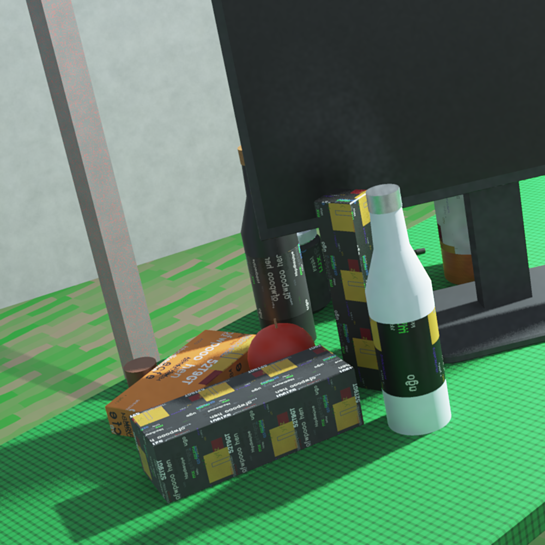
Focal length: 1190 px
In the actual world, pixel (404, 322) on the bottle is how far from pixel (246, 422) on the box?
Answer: 169 millimeters
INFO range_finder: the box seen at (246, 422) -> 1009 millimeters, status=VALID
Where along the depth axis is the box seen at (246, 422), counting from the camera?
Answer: 1009 millimeters
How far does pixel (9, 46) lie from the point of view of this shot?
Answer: 3510 millimeters
